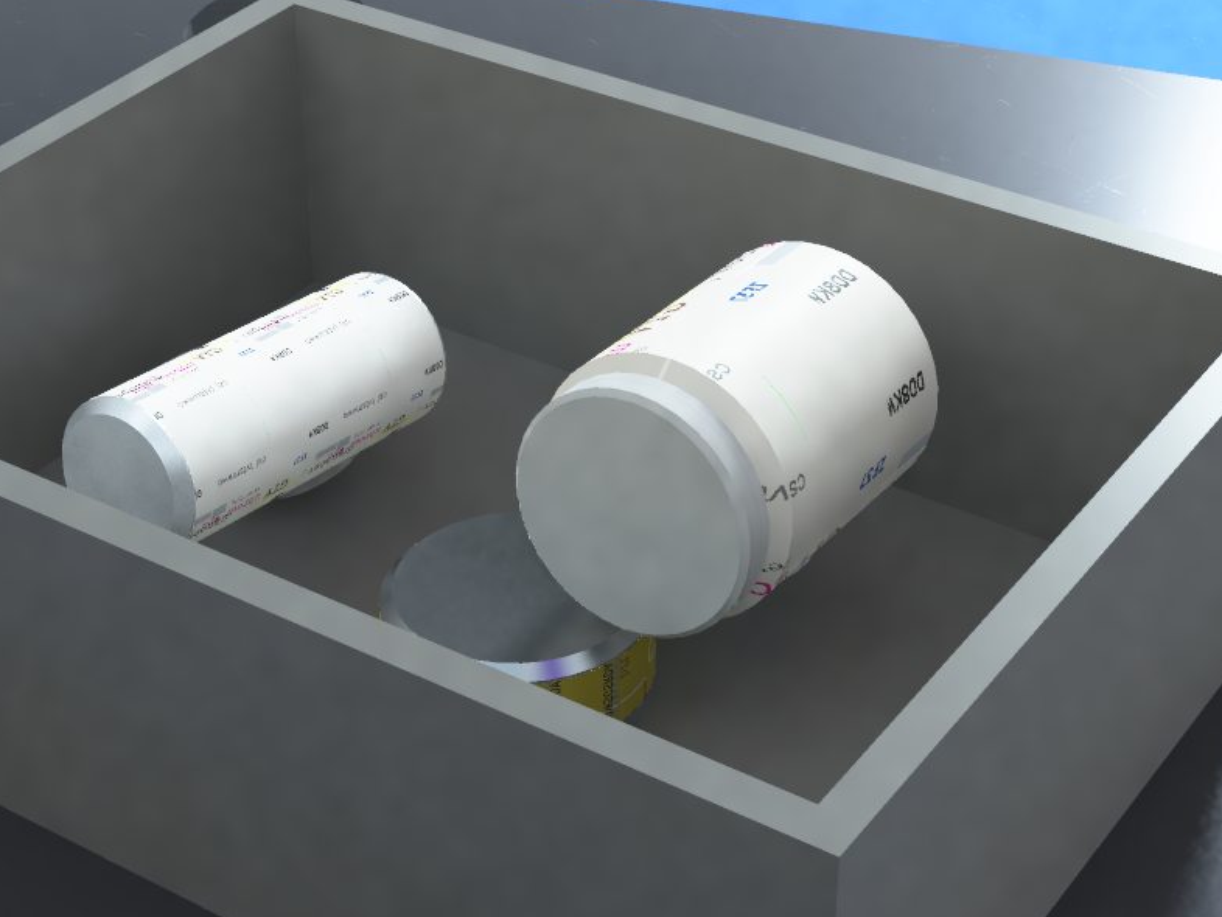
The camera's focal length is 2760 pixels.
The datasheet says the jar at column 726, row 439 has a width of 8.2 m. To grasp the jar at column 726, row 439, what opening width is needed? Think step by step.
8.2 m can't be right, so I'll go by the picture.
Depth ≈ 79.7 cm
Opposite edges: (647, 322), (809, 554)
Apparent span = √((809 - 647)² + (554 - 322)²) = 283 px
True span = depth × apparent span / focal length = 79.7 × 283 / 2760 = 8.2 cm
